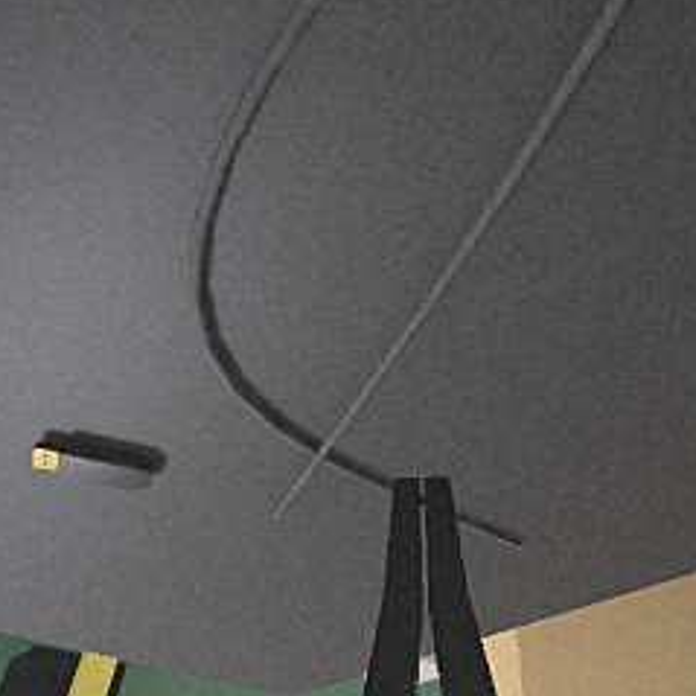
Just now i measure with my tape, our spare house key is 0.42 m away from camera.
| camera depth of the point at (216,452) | 0.243 m. |
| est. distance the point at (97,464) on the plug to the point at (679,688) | 0.546 m. |
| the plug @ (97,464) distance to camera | 0.239 m. |
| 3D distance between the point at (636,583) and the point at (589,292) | 0.25 m. |
